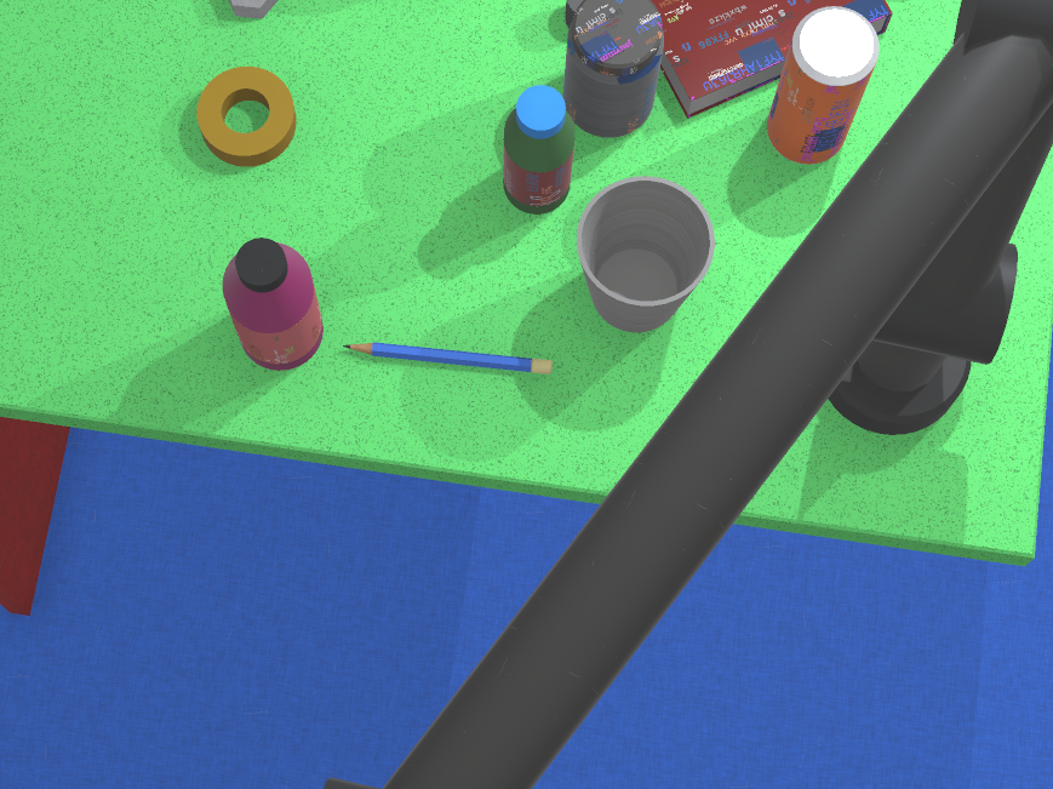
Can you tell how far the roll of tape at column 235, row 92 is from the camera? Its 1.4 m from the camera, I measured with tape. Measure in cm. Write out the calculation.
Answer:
Depth ≈ 140.0 cm (given)
No estimate is needed, so the answer is 140.0 cm.
